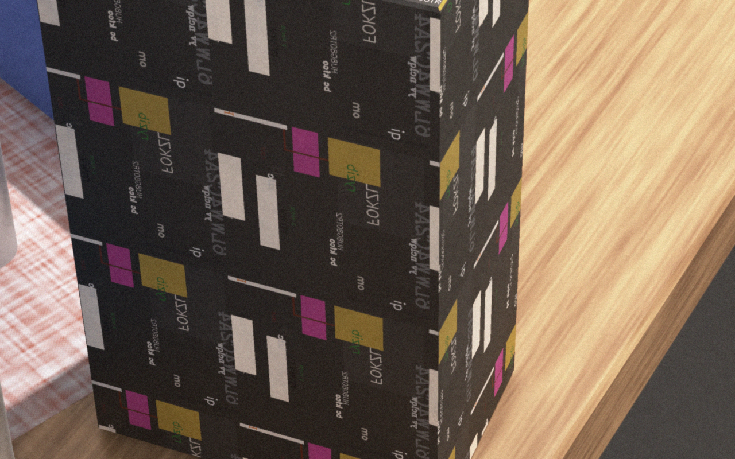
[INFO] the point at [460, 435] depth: 56.4 cm.
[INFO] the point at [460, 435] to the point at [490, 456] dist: 2.3 cm.
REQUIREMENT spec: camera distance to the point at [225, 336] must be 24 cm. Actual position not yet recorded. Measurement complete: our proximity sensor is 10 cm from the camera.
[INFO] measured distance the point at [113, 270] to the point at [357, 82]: 10.3 cm.
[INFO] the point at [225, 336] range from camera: 54.8 cm.
